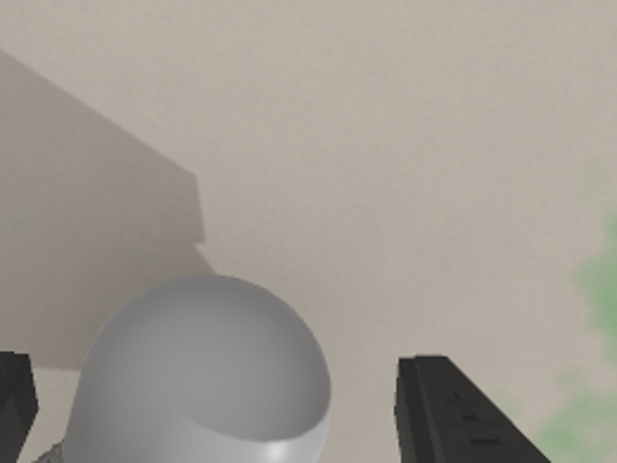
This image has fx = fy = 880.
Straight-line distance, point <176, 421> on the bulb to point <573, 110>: 0.062 m.
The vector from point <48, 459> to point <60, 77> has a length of 0.047 m.
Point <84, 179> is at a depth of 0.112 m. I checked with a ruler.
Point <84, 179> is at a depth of 0.112 m.
